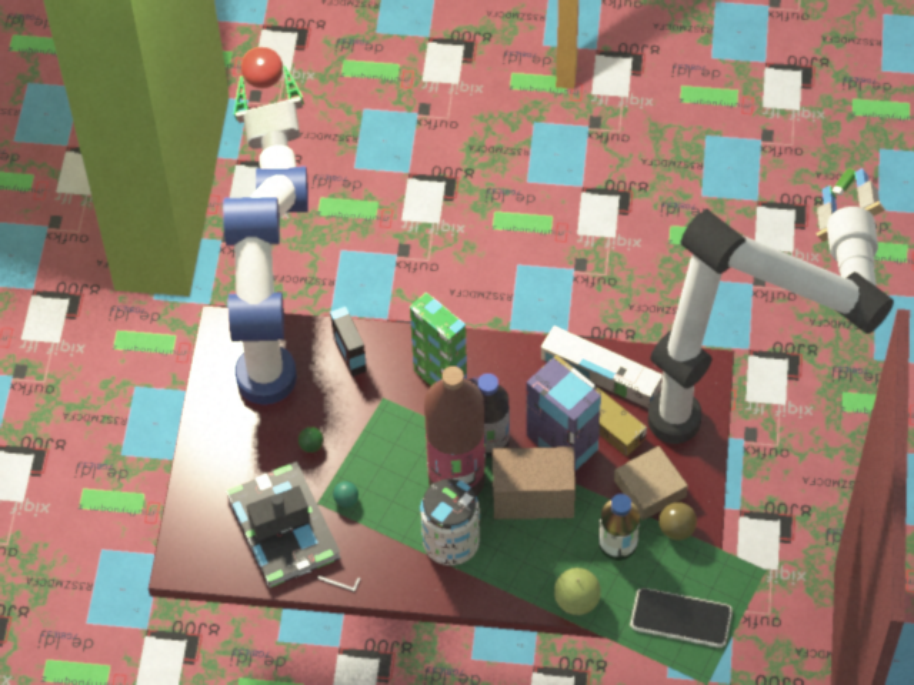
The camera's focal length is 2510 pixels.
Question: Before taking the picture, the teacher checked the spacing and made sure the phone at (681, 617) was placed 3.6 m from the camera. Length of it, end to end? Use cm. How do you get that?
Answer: Distance from the camera = 360.0 cm (given)
Endpoints: (635, 608), (727, 627)
Size in pixels = √((727 − 635)² + (627 − 608)²) = 94 px
Physical size = distance from the camera × size in pixels / focal length = 360.0 × 94 / 2510 = 13.5 cm
